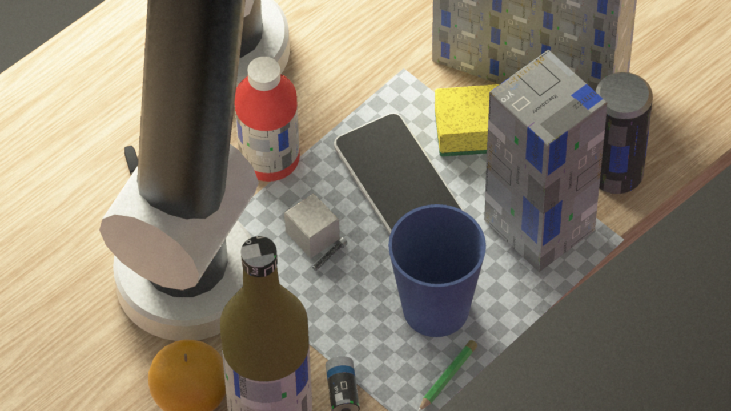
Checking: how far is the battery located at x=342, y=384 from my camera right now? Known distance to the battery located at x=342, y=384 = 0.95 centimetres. Roughly 283 centimetres. The 0.95 centimetres figure must have the wrong number or unit.
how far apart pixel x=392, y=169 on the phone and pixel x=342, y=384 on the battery Roughly 25 centimetres
